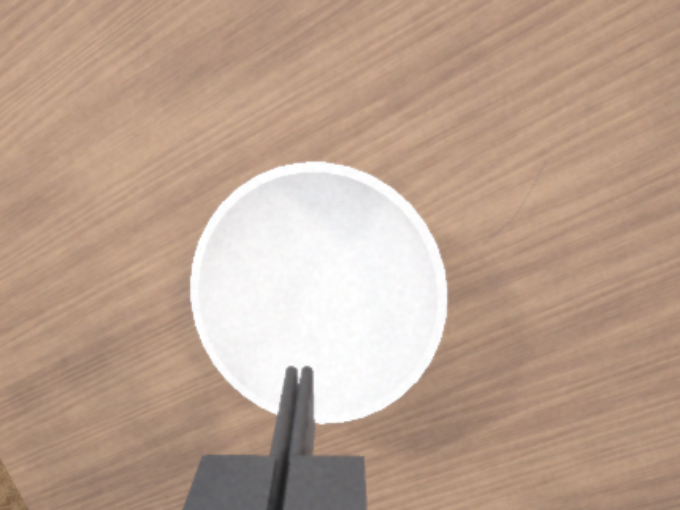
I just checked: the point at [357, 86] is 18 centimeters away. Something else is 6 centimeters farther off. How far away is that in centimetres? That would be 24 centimeters.
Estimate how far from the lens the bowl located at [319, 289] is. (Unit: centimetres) 18.3 centimeters from the camera.
